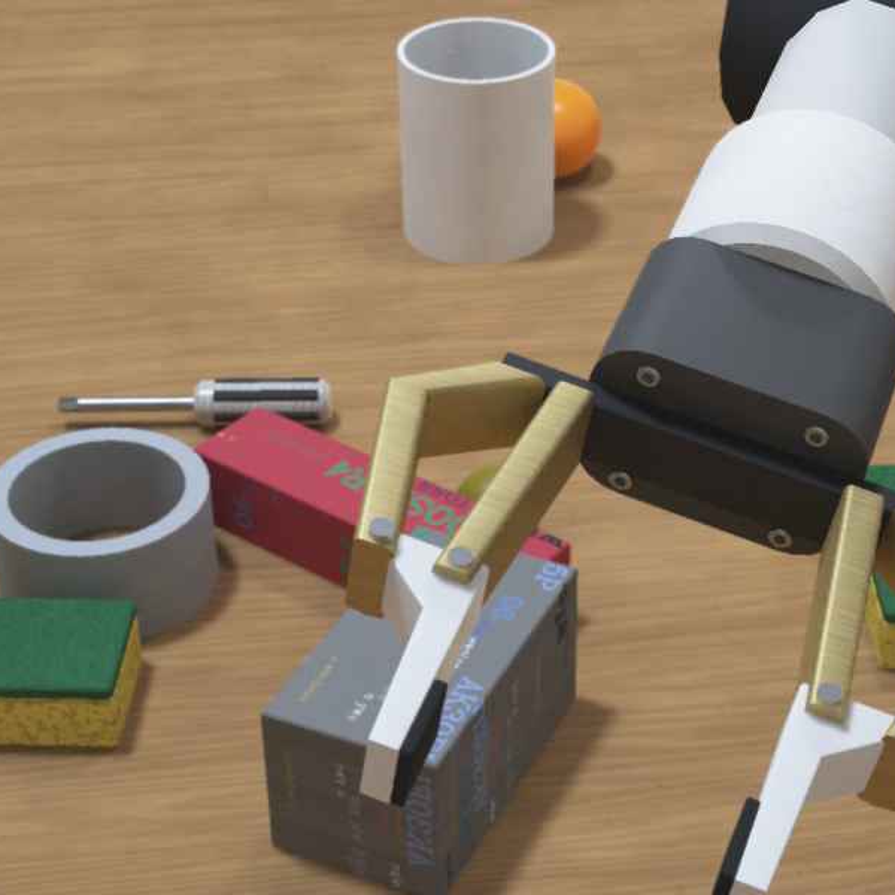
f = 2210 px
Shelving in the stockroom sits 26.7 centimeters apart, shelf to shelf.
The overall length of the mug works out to 13.8 centimeters.
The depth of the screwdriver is 106.5 centimeters.
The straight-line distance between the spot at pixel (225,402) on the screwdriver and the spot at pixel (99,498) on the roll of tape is 9.2 centimeters.
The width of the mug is 8.2 centimeters.
